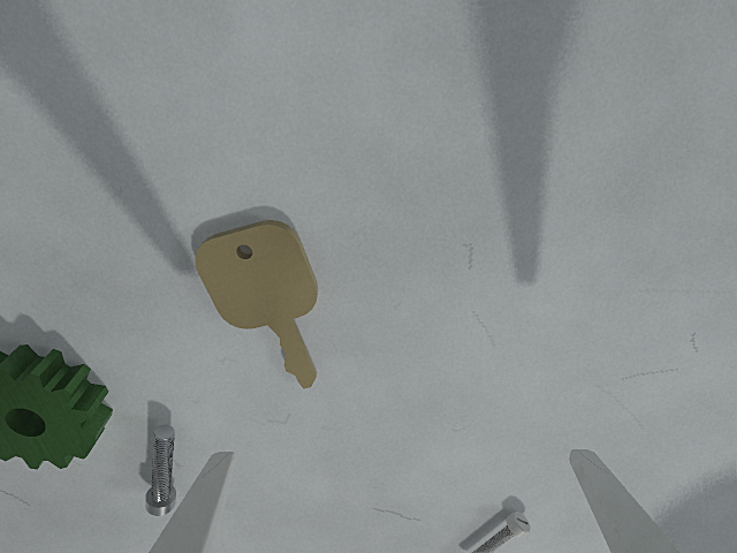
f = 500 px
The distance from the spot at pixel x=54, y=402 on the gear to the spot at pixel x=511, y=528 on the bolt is 14.6 centimetres.
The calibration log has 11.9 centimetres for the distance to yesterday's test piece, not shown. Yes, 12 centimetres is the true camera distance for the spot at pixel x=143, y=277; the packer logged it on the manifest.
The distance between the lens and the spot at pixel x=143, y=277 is 12 centimetres.
